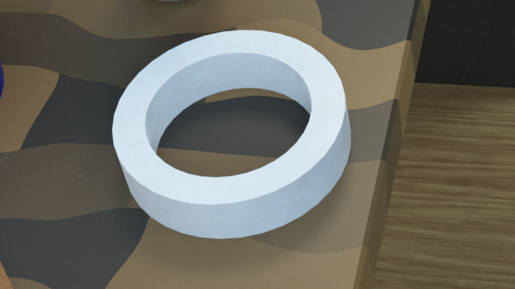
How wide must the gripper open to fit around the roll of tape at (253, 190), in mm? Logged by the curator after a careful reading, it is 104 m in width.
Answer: That 104 m doesn't fit this picture. I'd estimate 104 millimetres.
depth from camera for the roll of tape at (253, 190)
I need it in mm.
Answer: approx. 595 millimetres
